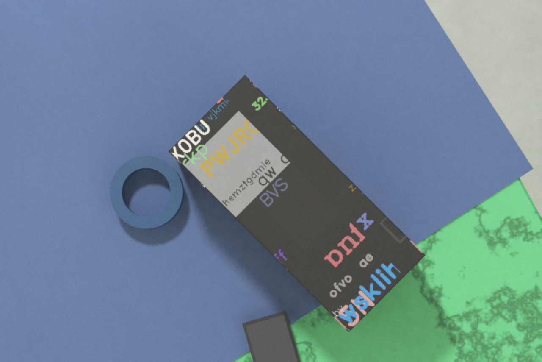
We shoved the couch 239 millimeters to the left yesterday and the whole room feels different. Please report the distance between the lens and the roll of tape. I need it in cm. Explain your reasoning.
True size ≈ 4.8 cm
Edge pixels: (120, 218), (172, 167)
Size in pixels = √((172 − 120)² + (218 − 167)²) = 73 px
Focal length ≈ 1640 px
Distance from the camera = focal length × true size ÷ size in pixels = 1640 × 4.8 ÷ 73 = 107.8 cm
